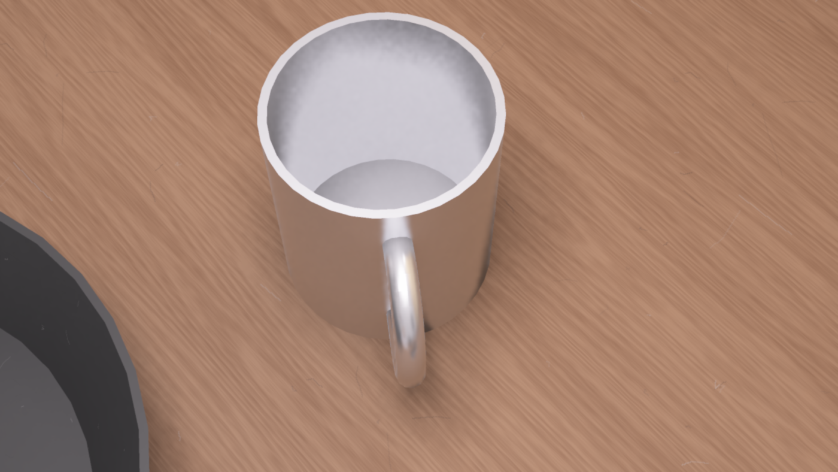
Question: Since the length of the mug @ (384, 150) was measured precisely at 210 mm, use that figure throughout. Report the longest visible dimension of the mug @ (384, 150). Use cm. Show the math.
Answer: True size ≈ 21.0 cm, as given
There's nothing to calculate: the length is 21.0 cm.
